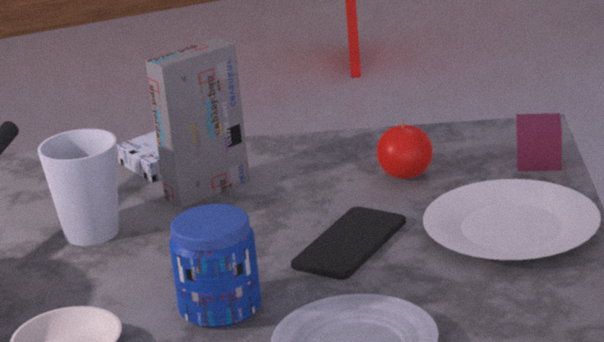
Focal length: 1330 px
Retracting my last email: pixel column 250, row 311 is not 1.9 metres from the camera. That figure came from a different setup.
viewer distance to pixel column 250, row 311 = 1.4 metres.
